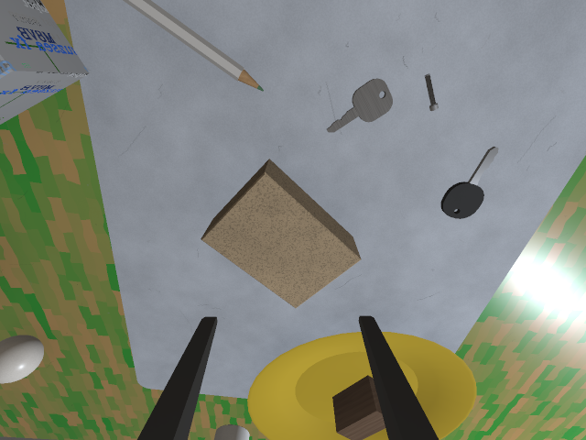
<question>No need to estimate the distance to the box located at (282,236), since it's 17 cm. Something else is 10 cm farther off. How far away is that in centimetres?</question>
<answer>That would be 27 cm.</answer>
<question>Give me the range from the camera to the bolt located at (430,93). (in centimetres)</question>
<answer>It's 15.6 cm away.</answer>
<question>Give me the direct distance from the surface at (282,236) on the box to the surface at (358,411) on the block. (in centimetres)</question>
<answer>It comes to 21 cm.</answer>
